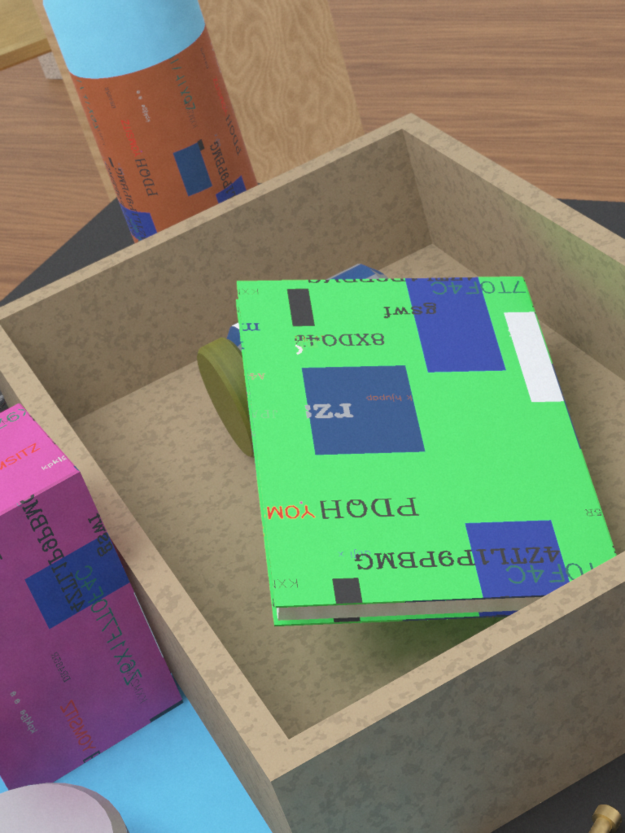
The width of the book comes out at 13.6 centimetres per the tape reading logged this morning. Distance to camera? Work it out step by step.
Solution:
Physical size ≈ 13.6 cm (from the question)
Opposite edges: (254, 462), (572, 425)
Size in pixels = √((572 − 254)² + (462 − 425)²) = 320 px
Focal length ≈ 1620 px
Depth = focal length × physical size ÷ size in pixels = 1620 × 13.6 ÷ 320 = 68.8 cm
